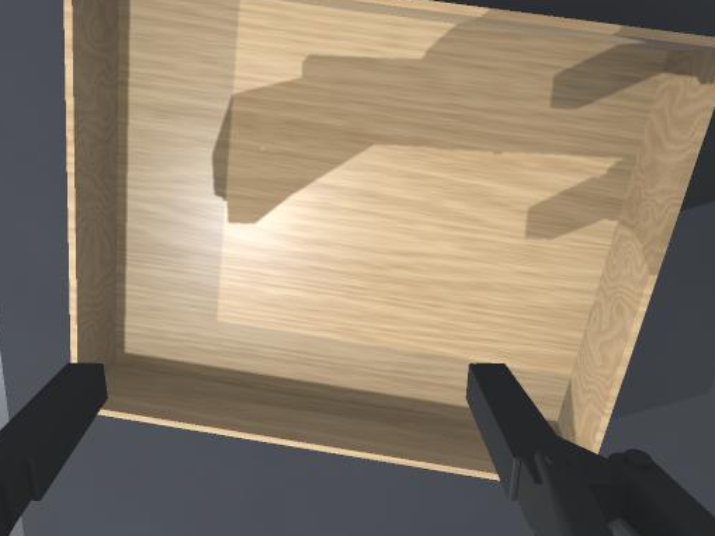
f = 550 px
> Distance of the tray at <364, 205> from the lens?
211 mm
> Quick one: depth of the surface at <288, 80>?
196 mm
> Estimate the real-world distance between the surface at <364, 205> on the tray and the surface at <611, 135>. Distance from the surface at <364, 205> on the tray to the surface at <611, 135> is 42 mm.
42 mm
